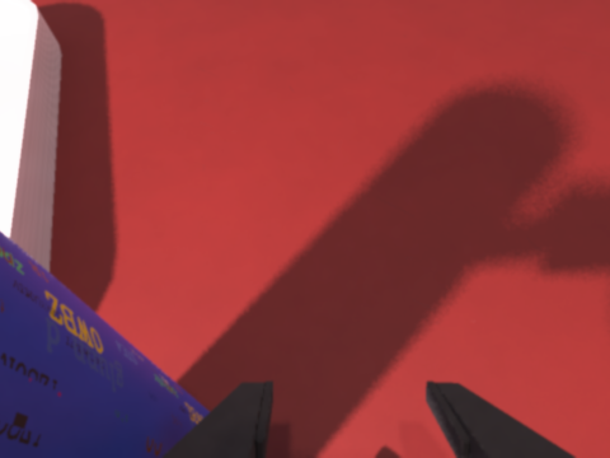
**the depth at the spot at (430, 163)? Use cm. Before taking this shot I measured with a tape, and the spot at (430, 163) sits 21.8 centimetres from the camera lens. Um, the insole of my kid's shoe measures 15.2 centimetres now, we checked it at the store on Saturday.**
21.8

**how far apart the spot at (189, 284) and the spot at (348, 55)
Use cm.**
17.7

